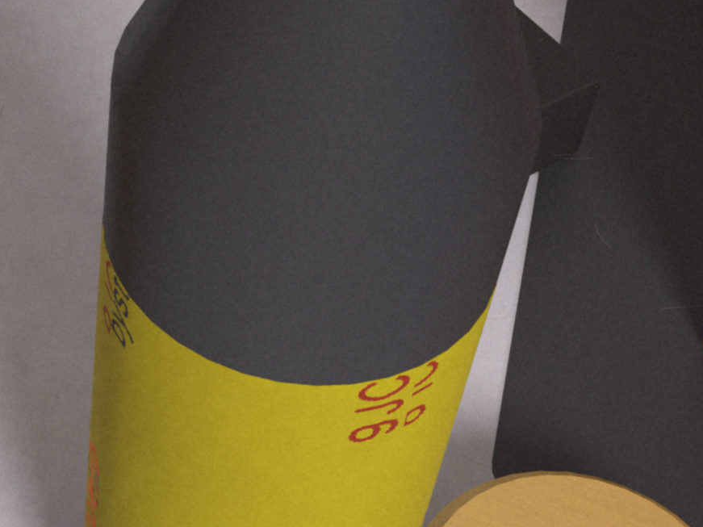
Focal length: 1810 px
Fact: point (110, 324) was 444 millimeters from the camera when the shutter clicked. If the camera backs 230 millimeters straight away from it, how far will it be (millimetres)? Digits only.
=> 674
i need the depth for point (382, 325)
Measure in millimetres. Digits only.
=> 404
